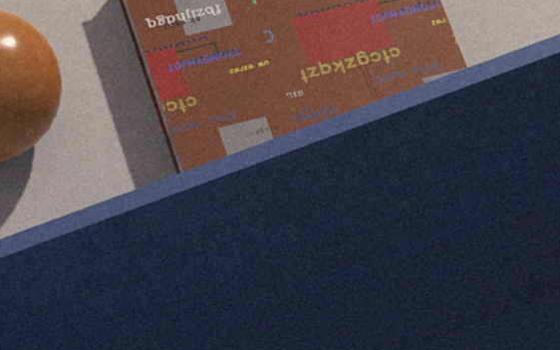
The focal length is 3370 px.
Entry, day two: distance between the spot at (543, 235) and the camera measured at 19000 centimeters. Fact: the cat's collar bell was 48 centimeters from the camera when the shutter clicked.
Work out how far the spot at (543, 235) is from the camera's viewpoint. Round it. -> About 130 centimeters, going by the photo. Is 19000 centimeters a typo?
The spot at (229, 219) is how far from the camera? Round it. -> approx. 120 centimeters
